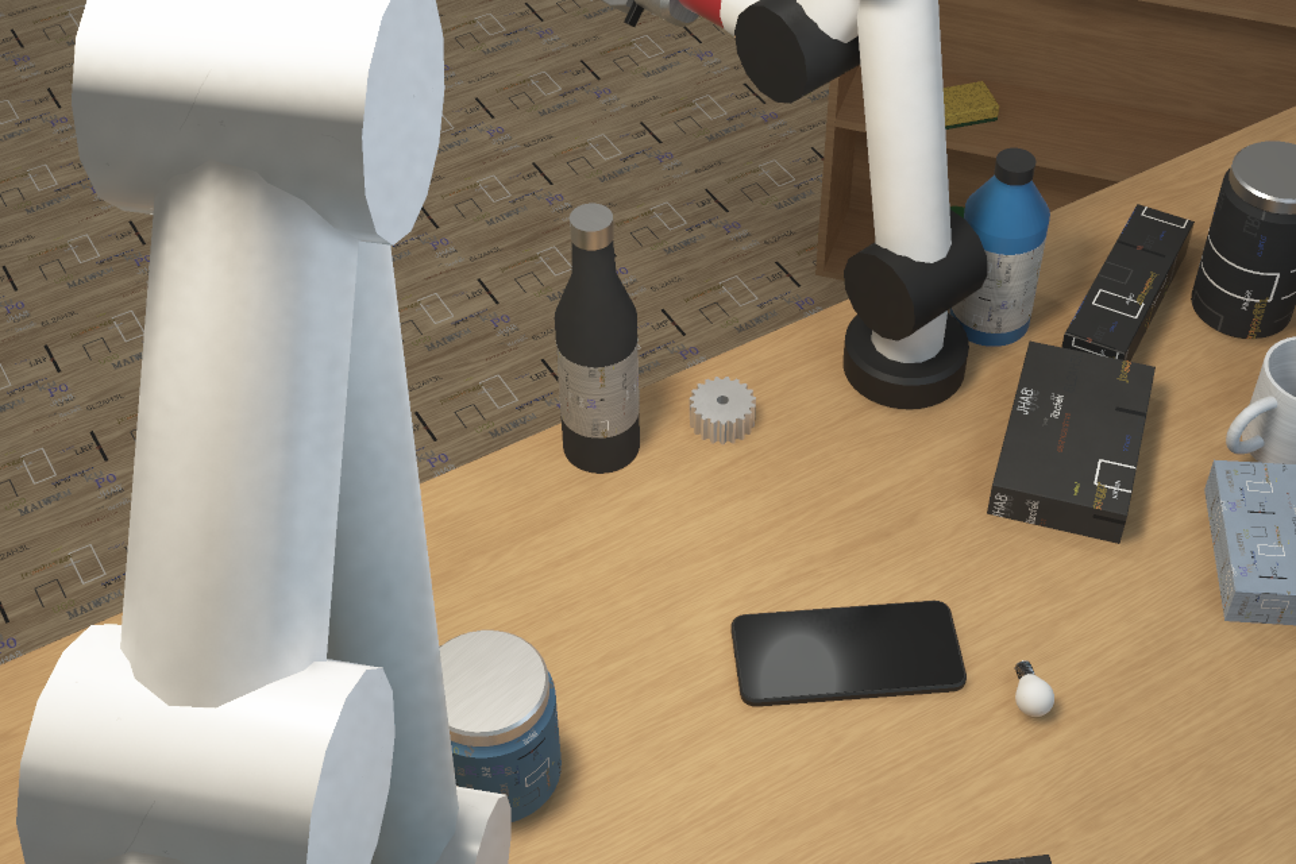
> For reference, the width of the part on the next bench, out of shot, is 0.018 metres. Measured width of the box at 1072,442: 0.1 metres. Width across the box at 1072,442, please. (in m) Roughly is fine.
0.1
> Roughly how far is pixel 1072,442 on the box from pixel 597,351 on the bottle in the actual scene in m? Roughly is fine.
0.4
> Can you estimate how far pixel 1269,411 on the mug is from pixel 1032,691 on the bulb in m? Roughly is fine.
0.3
